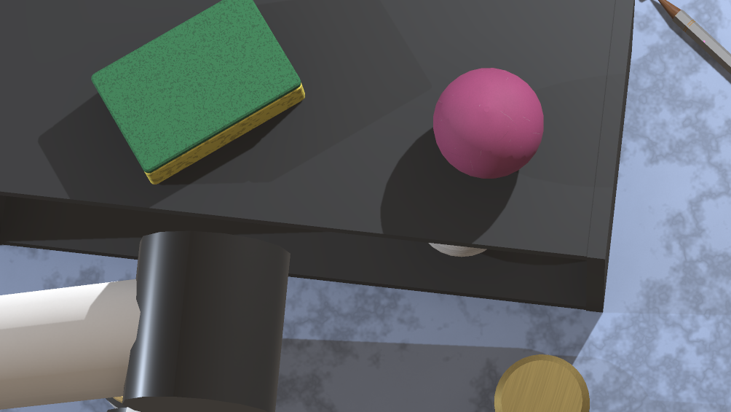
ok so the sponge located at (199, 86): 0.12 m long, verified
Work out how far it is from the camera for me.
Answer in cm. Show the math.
Physical span ≈ 12.0 cm (as stated)
Edge pixels: (120, 131), (277, 41)
Apparent span = sqrt((277 - 120)^2 + (131 - 41)^2) = 181 px
Focal length ≈ 3020 px
Distance from the camera = focal length * physical span / apparent span = 3020 * 12.0 / 181 = 200.2 cm
